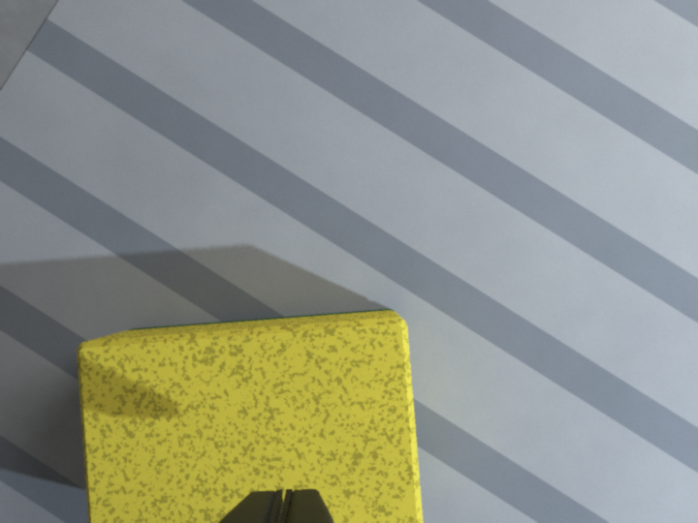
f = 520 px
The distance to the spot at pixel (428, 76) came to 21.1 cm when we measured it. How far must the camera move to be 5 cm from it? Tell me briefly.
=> That comes to 16.1 cm.
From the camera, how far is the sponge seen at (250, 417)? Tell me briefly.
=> Depth: 16.9 cm.
